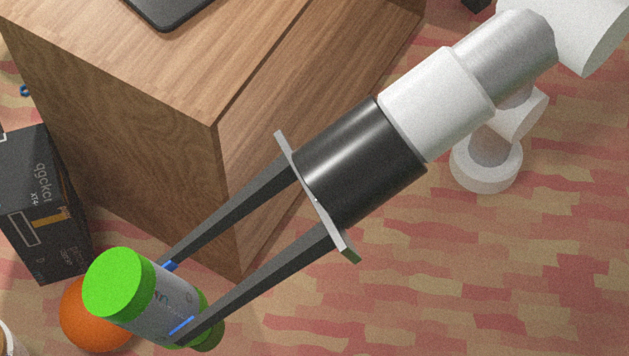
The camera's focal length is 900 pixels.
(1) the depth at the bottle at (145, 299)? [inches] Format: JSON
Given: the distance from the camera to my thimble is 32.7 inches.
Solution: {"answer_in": 21.1}
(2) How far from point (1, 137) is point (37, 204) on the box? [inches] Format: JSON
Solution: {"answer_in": 3.2}
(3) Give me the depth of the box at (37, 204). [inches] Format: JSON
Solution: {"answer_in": 31.8}
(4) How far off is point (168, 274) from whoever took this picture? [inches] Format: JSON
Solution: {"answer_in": 22.1}
